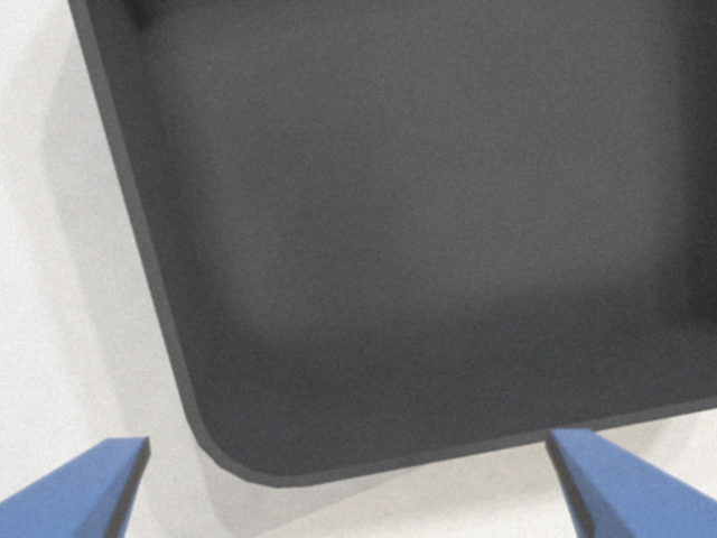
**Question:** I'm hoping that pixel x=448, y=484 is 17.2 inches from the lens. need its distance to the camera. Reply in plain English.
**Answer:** 13.5 inches or so.

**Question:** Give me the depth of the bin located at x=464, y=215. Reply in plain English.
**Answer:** 11.8 inches or so.

